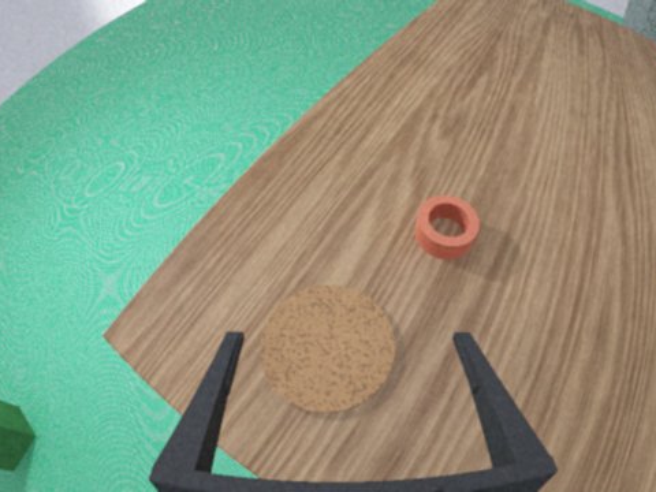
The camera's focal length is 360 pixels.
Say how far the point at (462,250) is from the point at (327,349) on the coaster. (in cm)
My estimate is 12.2 cm.

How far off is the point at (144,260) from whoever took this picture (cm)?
121.5 cm, roughly.

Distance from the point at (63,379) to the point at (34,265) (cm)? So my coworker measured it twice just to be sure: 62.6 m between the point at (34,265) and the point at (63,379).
Roughly 62.6 cm. The 62.6 m figure must have the wrong number or unit.

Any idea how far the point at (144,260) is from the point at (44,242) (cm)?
approx 66.4 cm

